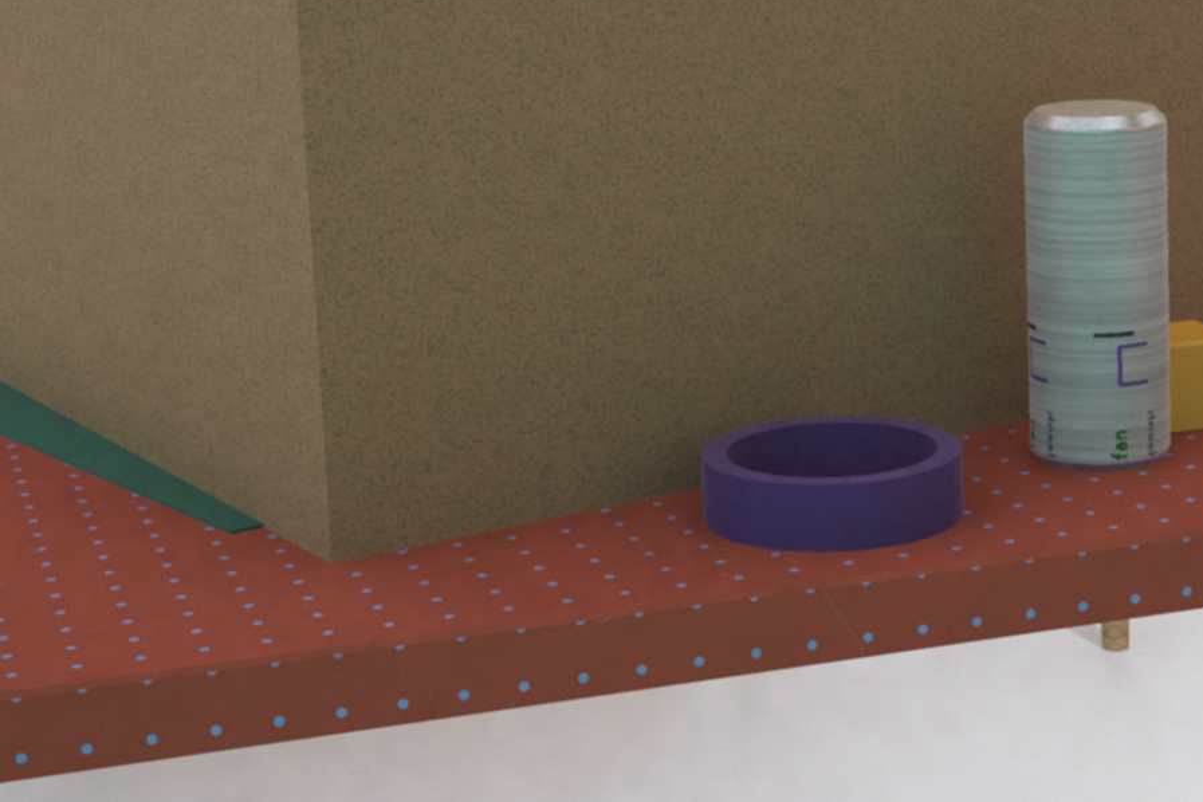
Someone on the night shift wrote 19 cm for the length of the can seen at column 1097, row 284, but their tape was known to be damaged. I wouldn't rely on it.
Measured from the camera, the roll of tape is 100 cm away.
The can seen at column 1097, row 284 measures 5 cm across.
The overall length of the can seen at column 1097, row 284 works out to 14 cm.
